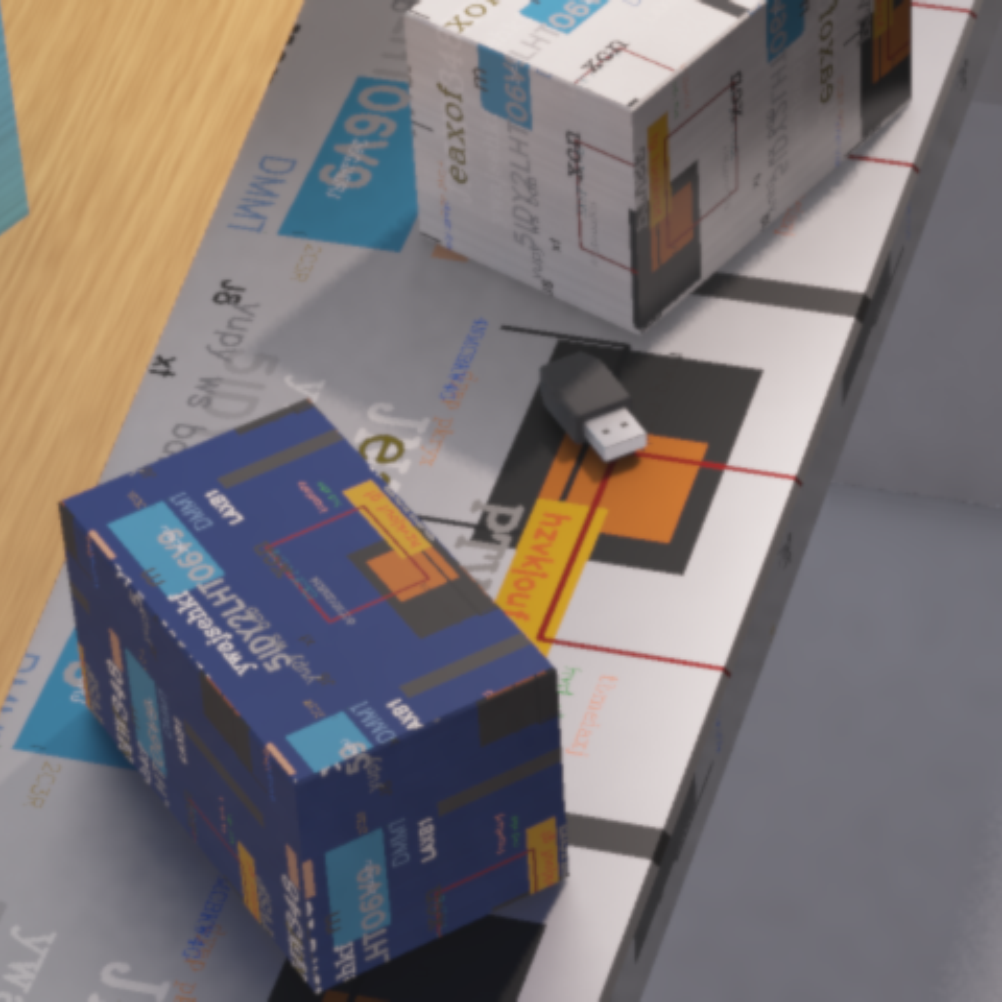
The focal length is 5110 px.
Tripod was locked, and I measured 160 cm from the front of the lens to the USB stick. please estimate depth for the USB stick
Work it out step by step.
Distance from the camera ≈ 160.0 cm (as stated)
So the depth is 160.0 cm.
